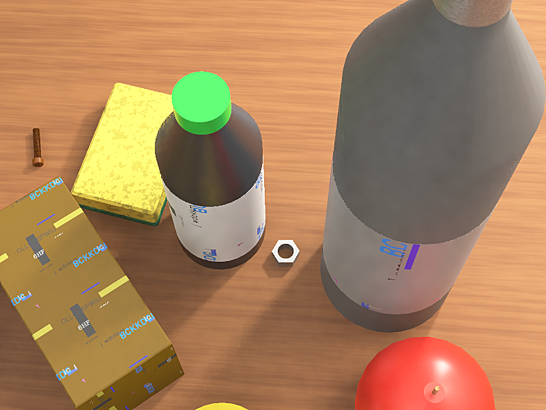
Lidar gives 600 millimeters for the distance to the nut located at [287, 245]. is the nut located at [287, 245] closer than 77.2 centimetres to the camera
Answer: Yes.
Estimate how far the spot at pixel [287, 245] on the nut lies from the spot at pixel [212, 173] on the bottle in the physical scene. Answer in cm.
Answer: It comes to 13.4 centimetres.
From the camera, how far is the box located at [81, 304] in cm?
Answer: The camera is 51.2 centimetres from the box located at [81, 304].
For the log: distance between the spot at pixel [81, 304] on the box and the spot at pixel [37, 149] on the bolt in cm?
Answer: I get 16.3 centimetres.
